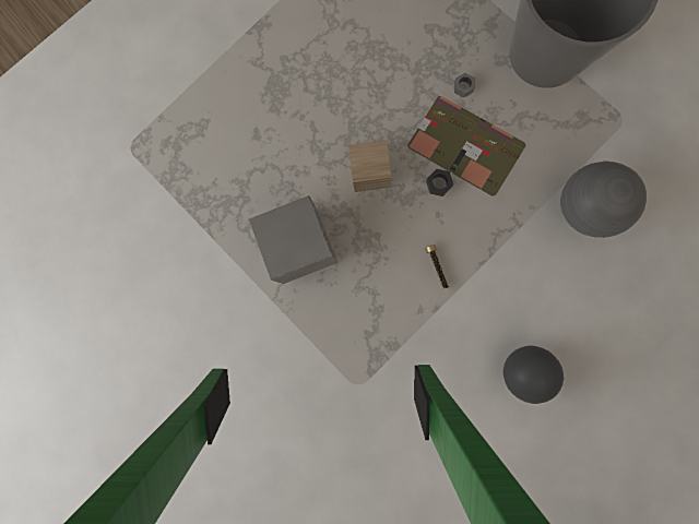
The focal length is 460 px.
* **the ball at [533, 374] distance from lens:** 33.2 centimetres
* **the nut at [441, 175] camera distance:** 38.7 centimetres
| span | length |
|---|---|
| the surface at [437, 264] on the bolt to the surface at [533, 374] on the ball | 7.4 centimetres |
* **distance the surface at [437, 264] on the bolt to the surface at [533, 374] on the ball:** 7.4 centimetres
